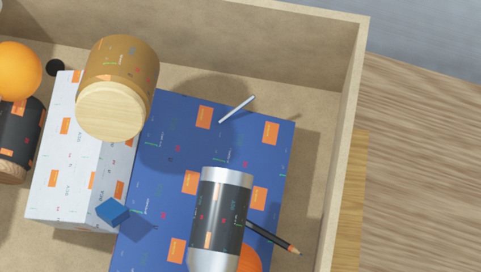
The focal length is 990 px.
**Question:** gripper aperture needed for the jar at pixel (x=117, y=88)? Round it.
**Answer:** 8 centimetres.

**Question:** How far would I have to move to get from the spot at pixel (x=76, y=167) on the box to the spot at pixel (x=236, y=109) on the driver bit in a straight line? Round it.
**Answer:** 20 centimetres.

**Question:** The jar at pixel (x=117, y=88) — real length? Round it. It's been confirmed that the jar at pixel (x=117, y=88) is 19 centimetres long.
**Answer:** 19 centimetres.

